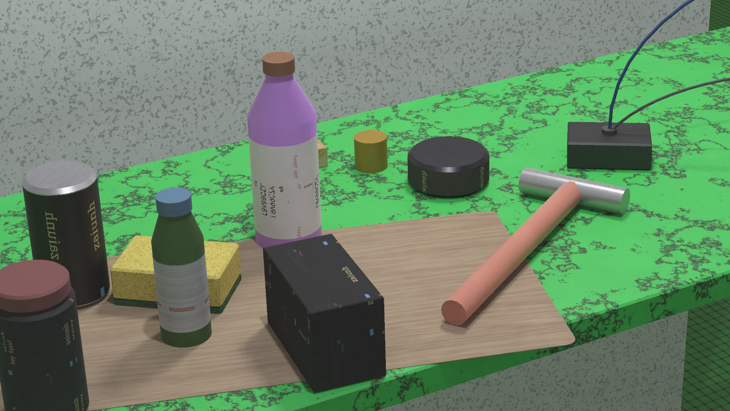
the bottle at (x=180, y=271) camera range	132 cm
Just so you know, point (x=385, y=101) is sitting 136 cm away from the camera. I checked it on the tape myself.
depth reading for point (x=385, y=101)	136 cm
